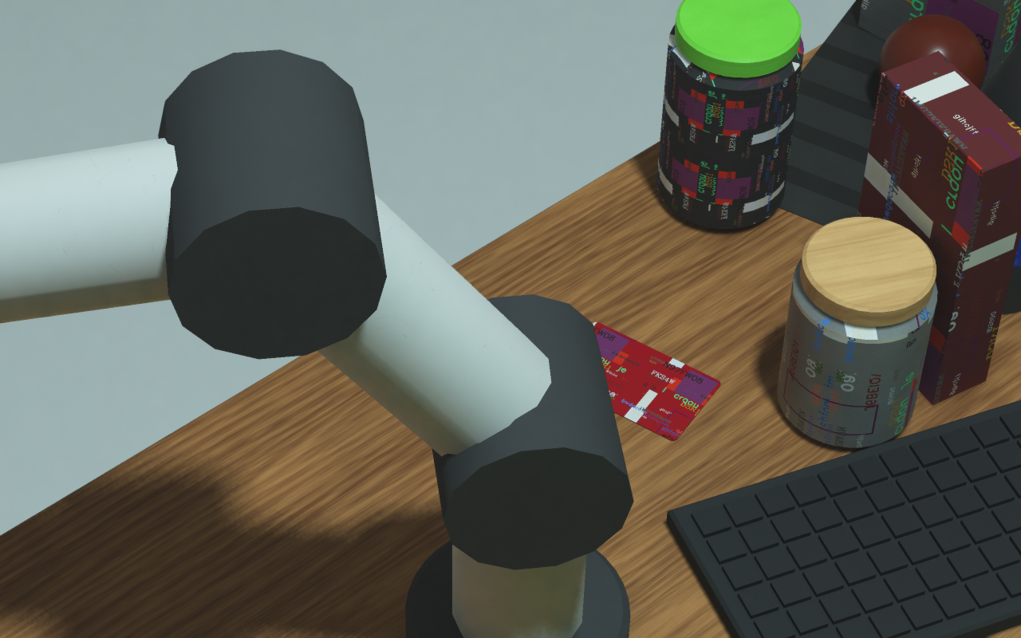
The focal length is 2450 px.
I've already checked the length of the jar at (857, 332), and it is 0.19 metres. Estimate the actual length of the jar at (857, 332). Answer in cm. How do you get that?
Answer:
Physical size = 19.0 cm (your figure)
So the length is 19.0 cm.
